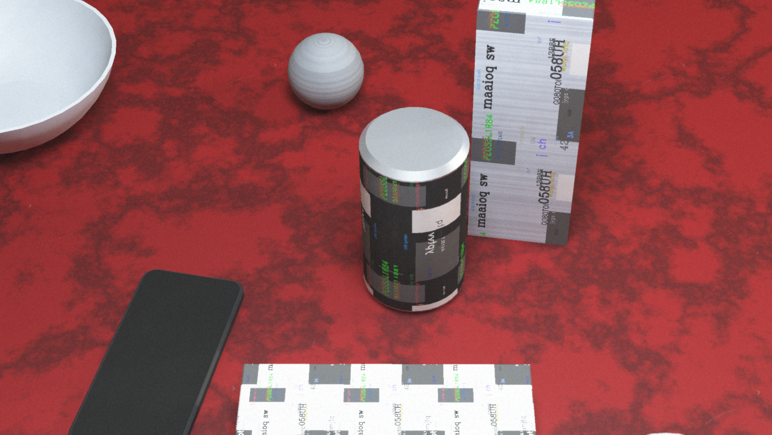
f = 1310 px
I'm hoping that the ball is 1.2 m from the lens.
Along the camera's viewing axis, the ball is 0.95 m out.
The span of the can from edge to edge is 0.06 m.
